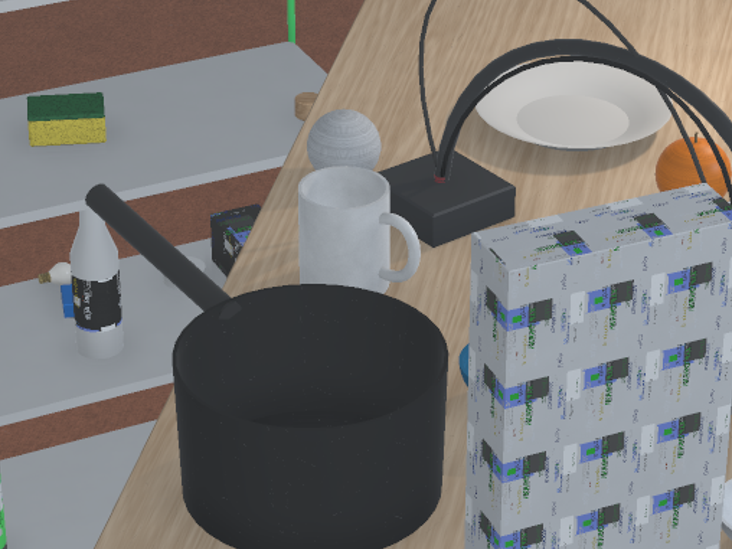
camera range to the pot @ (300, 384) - 1.99 metres
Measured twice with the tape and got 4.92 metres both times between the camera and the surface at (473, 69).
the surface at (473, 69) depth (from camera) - 4.92 metres
